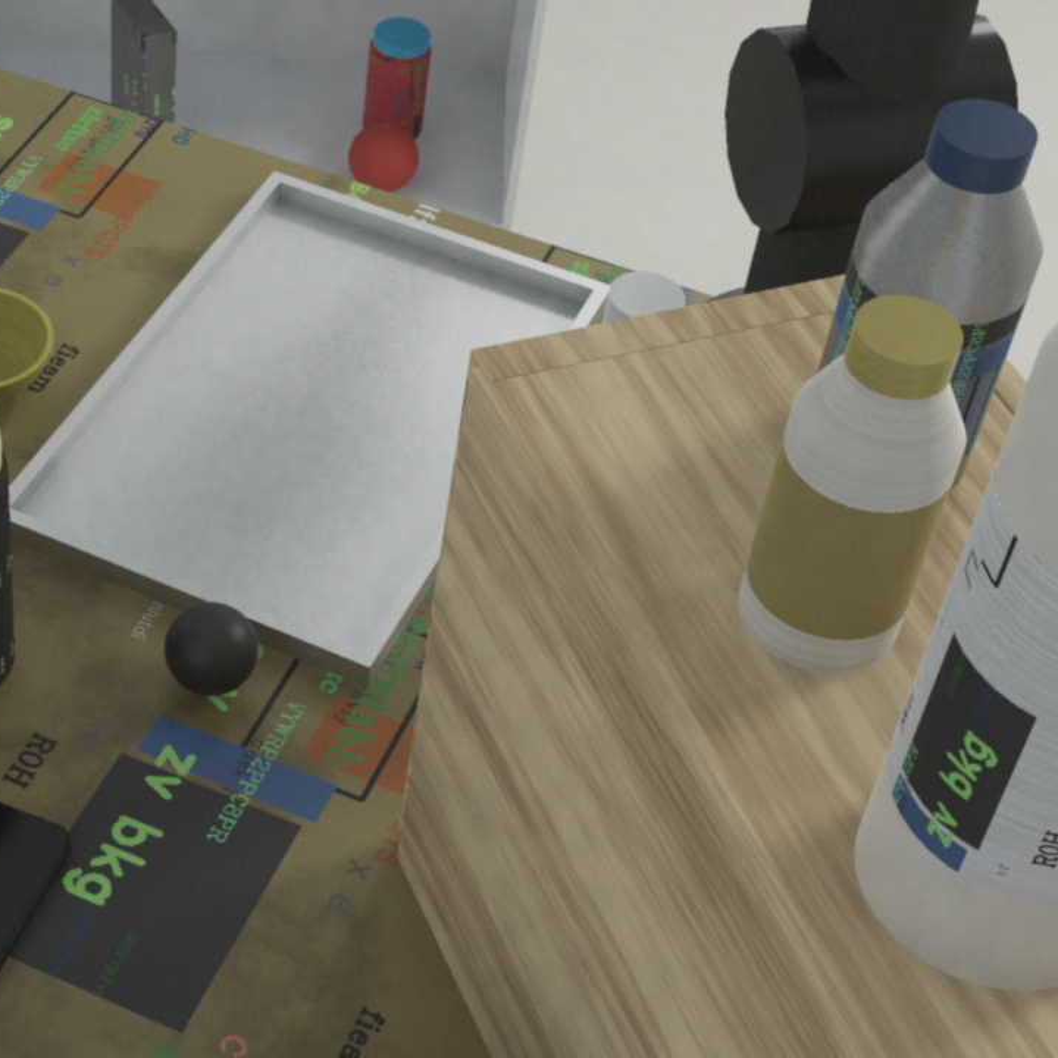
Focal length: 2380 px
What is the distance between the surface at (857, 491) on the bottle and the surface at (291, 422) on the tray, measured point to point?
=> around 55 cm
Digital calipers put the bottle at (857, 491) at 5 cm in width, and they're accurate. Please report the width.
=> 5 cm
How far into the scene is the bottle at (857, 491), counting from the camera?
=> around 69 cm
